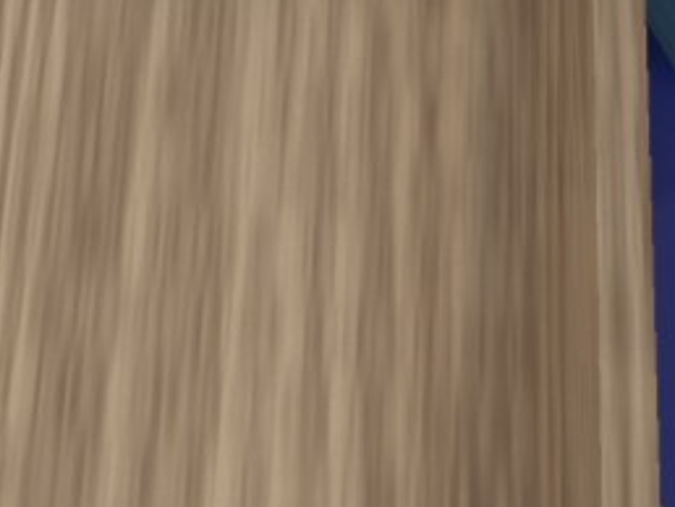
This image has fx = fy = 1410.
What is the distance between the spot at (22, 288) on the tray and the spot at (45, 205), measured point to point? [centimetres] 1.2 centimetres
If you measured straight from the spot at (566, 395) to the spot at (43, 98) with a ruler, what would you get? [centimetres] 8.1 centimetres
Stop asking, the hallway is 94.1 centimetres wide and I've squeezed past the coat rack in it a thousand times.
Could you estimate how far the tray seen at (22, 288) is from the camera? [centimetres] 18.4 centimetres
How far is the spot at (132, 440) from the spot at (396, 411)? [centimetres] 3.6 centimetres
